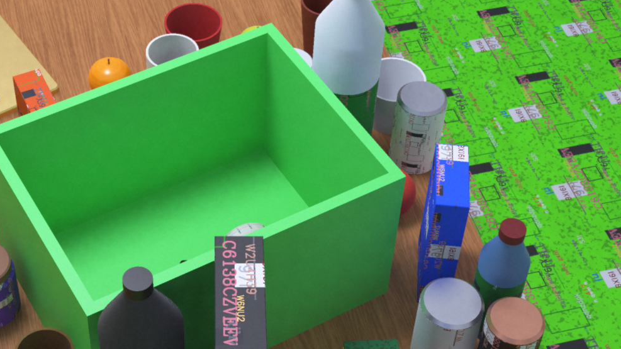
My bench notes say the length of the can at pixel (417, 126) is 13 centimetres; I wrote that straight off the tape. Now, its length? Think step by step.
True size = 13.0 cm (as stated)
Answer: 13.0 cm
